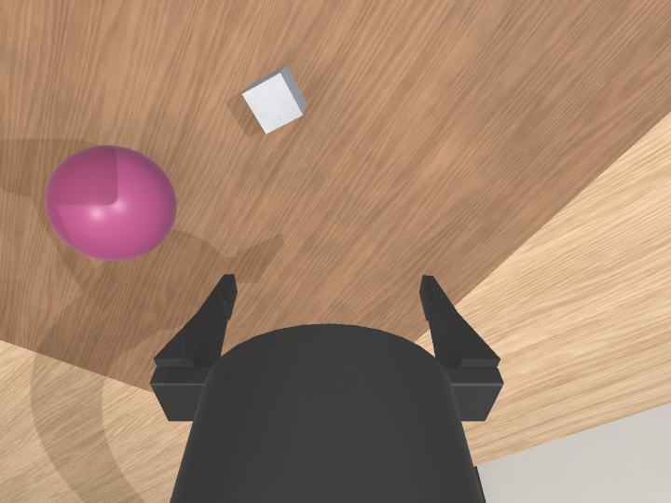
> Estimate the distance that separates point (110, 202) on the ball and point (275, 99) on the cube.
99 millimeters
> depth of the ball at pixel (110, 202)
Roughly 197 millimeters from the viewpoint.
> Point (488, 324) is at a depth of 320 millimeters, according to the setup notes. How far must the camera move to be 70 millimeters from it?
Going by the figure you gave, it's 250 millimeters.
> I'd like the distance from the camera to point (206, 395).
The camera is 93 millimeters from point (206, 395).
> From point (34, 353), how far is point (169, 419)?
Straight line: 339 millimeters.
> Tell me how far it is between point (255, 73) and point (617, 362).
It comes to 375 millimeters.
